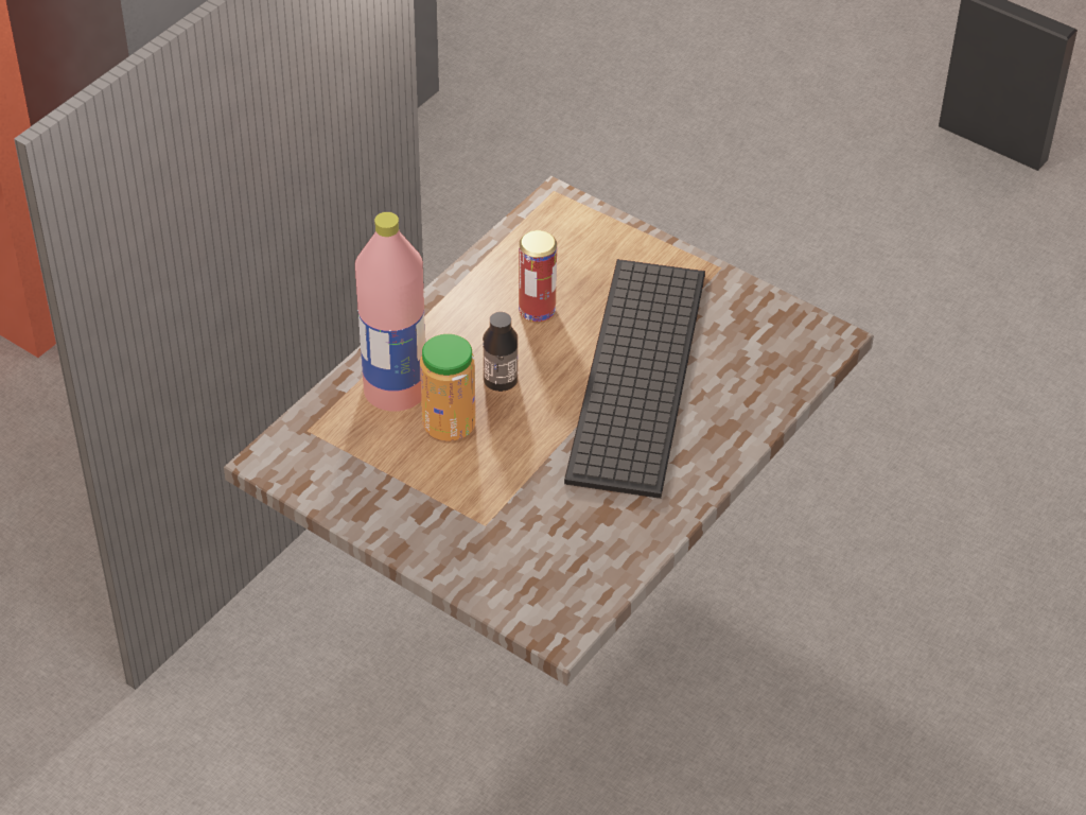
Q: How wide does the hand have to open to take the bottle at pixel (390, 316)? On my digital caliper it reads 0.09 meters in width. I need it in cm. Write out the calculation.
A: Physical size = 9.0 cm (from the question)
No estimate is needed, so the answer is 9.0 cm.
